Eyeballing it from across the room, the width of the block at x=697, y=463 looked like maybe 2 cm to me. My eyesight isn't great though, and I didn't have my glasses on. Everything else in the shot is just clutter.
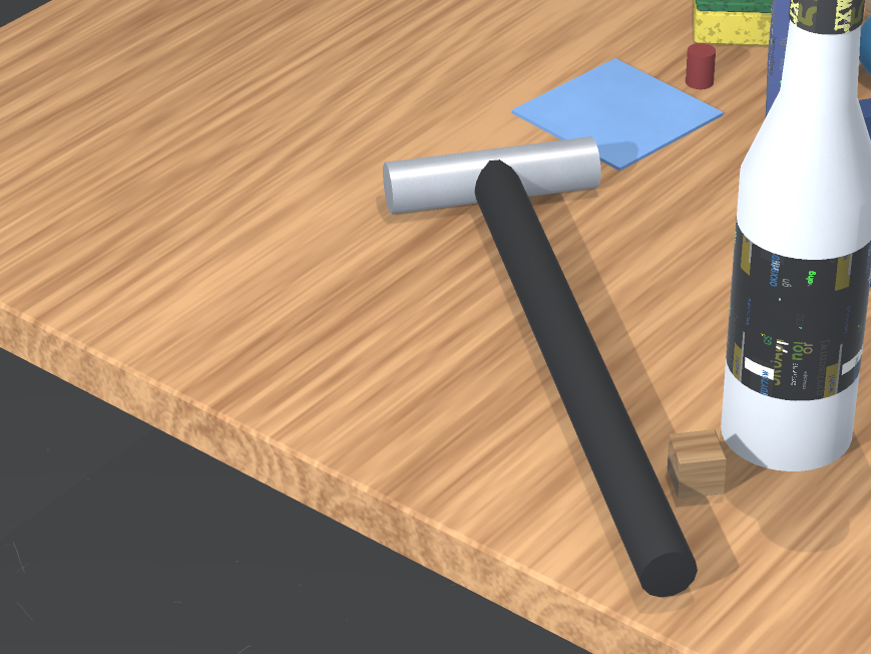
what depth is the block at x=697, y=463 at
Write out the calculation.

True span: about 2.7 cm
Edges: (667, 466), (726, 460)
Span in the image = sqrt((726 - 667)^2 + (466 - 460)^2) = 59 px
Focal length: about 2450 px
Depth = focal length * true span / span in the image = 2450 * 2.7 / 59 = 112.1 cm
